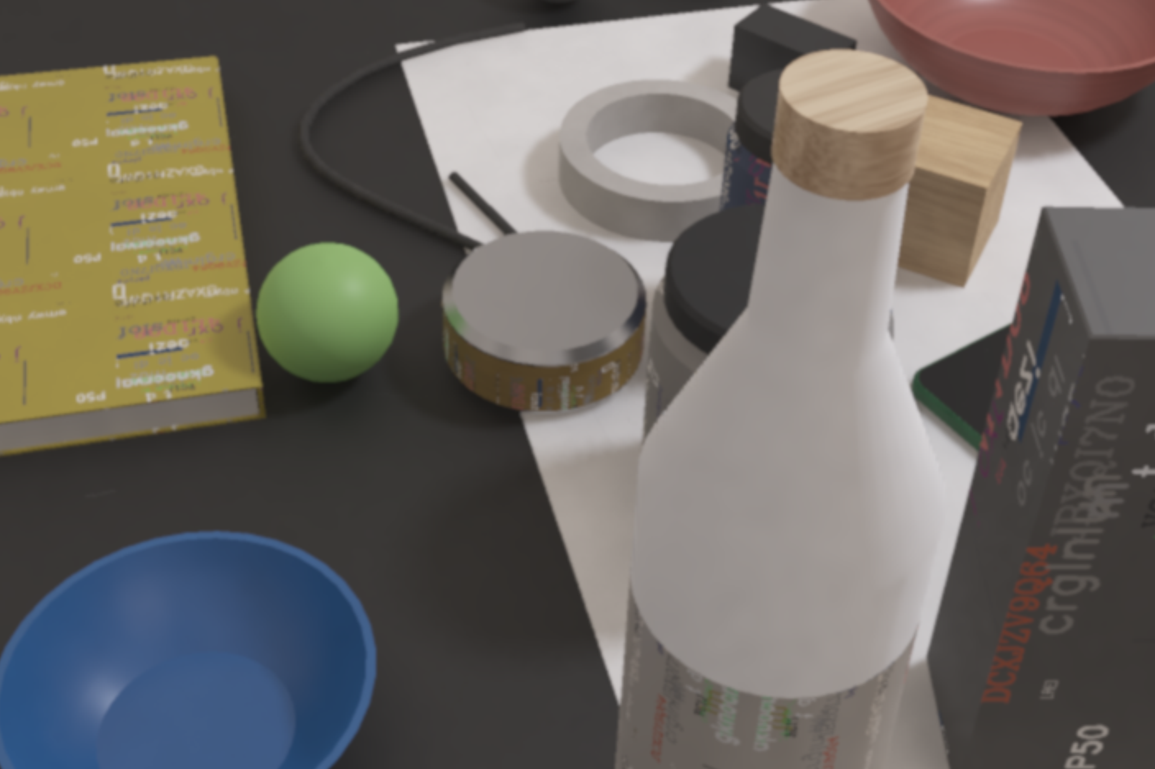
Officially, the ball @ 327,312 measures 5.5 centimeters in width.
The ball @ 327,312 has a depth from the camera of 65.7 centimeters.
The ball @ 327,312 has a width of 5.5 centimeters.
